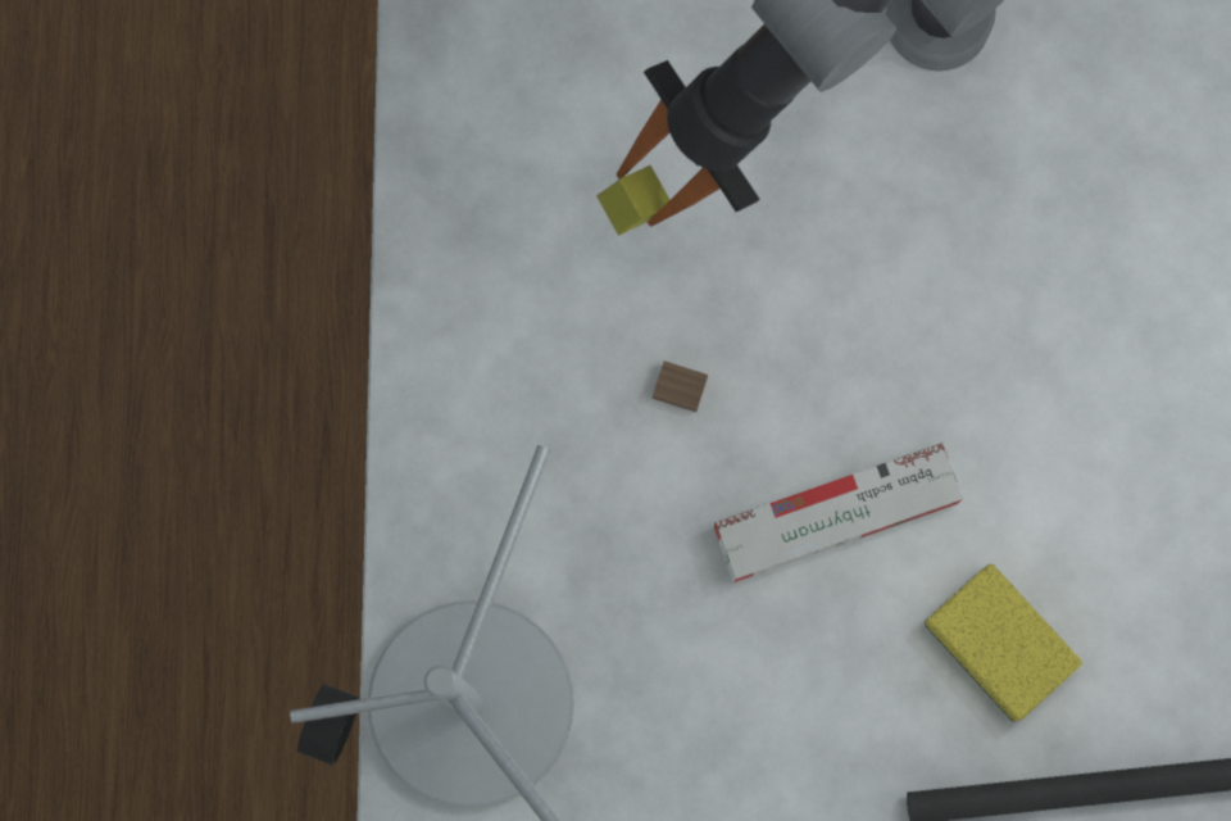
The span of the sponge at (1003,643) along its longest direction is 0.1 m.
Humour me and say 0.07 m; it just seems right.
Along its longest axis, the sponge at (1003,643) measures 0.1 m.
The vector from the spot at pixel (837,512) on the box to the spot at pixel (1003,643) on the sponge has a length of 0.16 m.
